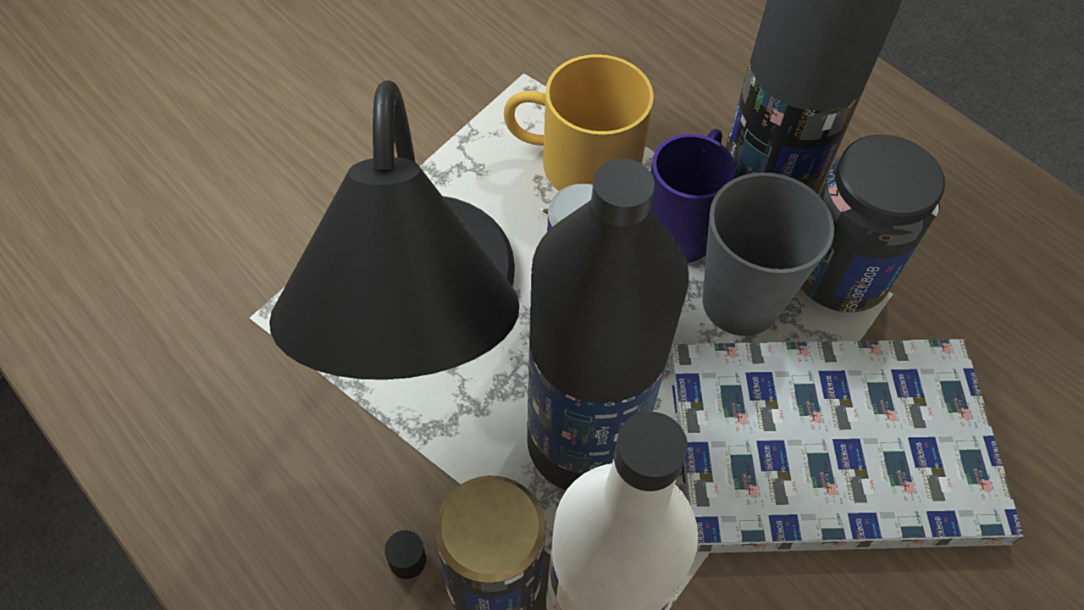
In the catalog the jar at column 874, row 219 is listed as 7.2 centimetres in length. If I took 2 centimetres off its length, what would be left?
It works out to 5.2 centimetres.
